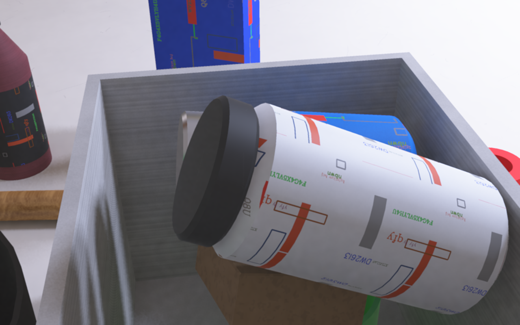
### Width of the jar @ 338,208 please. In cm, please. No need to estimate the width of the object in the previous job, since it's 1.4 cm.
6.2 cm

